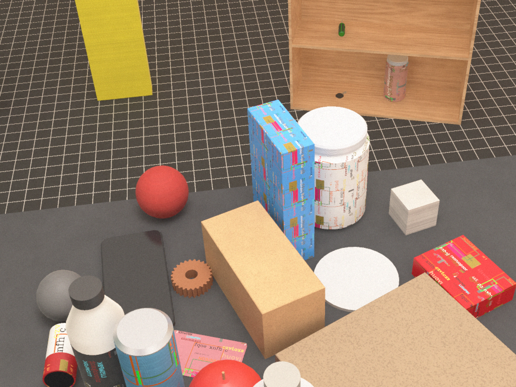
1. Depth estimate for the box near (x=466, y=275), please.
About 827 millimetres
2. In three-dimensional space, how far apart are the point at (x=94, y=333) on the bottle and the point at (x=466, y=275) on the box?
About 407 millimetres
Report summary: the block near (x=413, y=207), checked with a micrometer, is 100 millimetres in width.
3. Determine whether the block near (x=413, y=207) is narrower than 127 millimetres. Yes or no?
Yes
